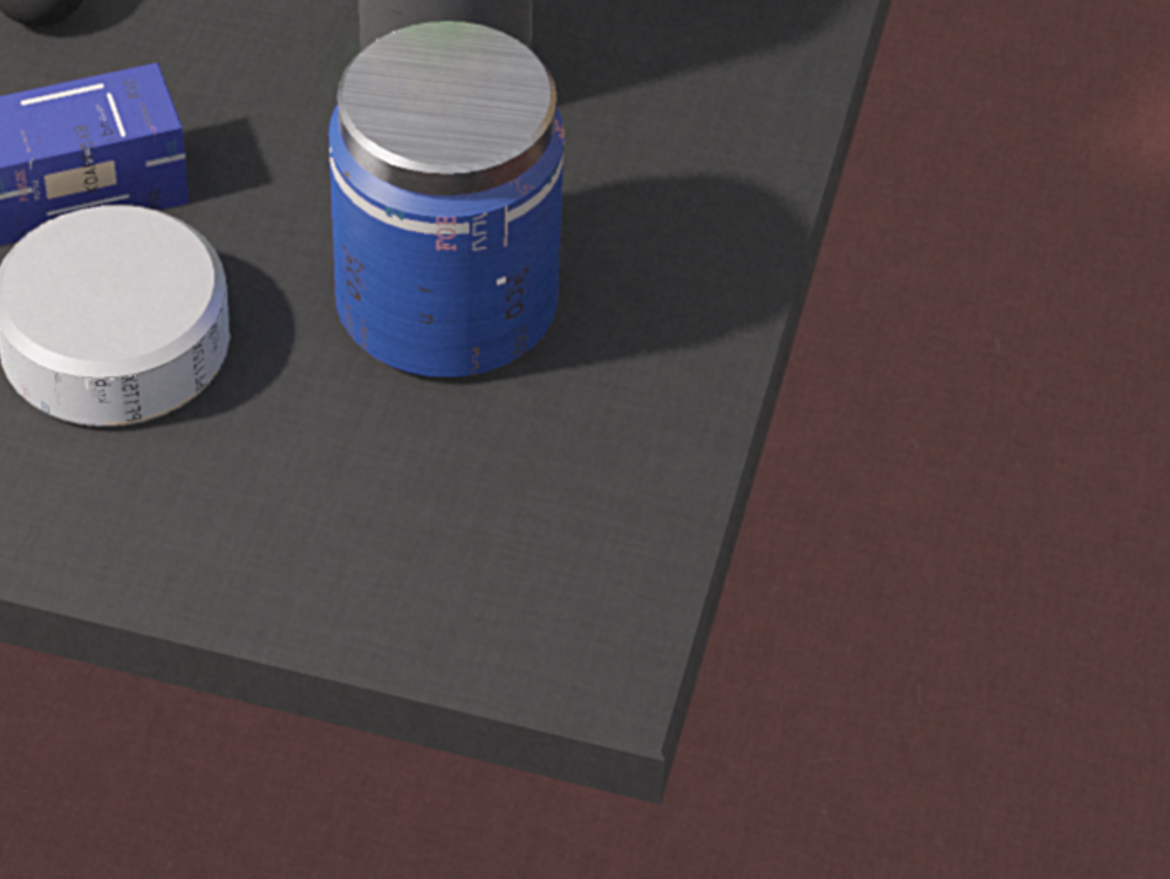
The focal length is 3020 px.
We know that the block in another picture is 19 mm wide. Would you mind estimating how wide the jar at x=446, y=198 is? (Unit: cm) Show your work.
Distance from the camera ≈ 106.5 cm
Edge pixels: (332, 199), (560, 199)
Span in the image = 560 − 332 = 228 px
Real span = distance from the camera × span in the image ÷ focal length = 106.5 × 228 ÷ 3020 = 8.0 cm
